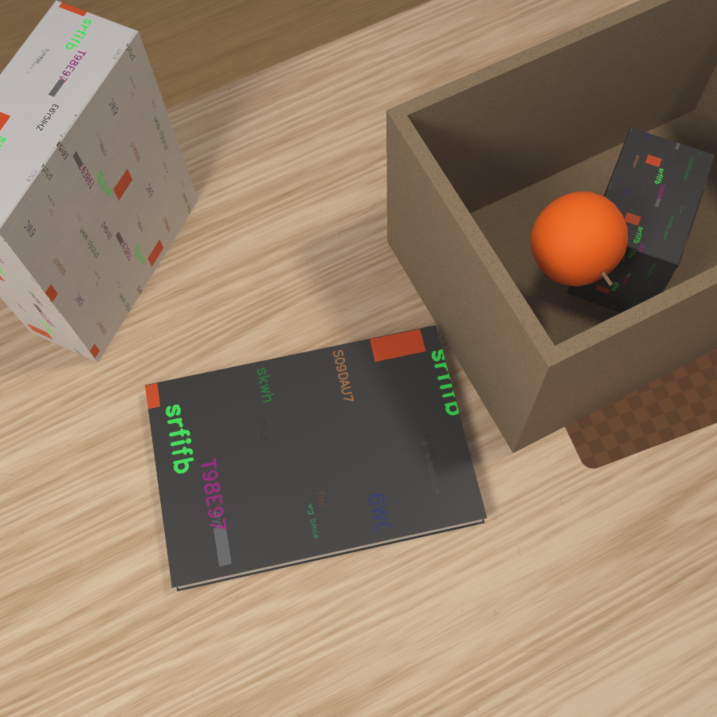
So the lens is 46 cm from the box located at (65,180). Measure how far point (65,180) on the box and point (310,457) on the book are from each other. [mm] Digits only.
197
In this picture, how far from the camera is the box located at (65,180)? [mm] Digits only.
460
